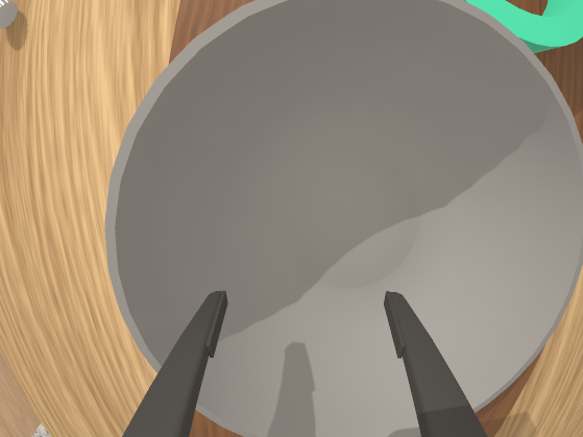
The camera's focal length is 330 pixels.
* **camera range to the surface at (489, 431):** 16.6 cm
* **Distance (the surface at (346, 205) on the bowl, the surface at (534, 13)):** 13 cm
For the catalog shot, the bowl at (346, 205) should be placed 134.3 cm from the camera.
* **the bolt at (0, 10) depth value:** 9 cm
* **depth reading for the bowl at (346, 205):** 12.2 cm
